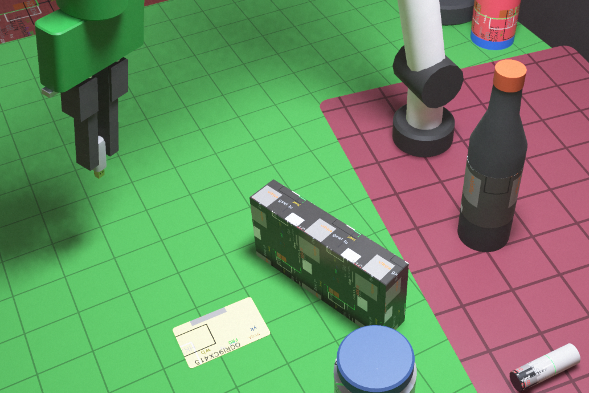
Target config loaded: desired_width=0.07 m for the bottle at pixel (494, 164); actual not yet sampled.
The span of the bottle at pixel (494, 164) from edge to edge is 0.058 m.
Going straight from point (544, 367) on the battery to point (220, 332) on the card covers 0.324 m.
